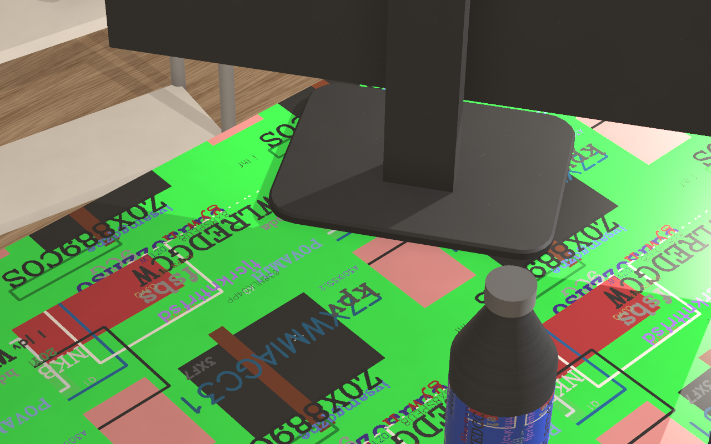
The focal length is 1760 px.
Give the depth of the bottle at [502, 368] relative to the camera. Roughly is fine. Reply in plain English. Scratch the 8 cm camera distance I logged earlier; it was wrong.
The range from the camera to the bottle at [502, 368] is 102 cm.
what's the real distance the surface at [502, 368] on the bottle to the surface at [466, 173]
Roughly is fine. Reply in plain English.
As the crow flies, the surface at [502, 368] on the bottle to the surface at [466, 173] is 37 cm.
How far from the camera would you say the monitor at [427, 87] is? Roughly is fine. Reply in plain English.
The distance from the camera to the monitor at [427, 87] is 129 cm.
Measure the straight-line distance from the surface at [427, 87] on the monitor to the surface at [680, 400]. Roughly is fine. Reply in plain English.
The segment joining the surface at [427, 87] on the monitor and the surface at [680, 400] has a length of 29 cm.
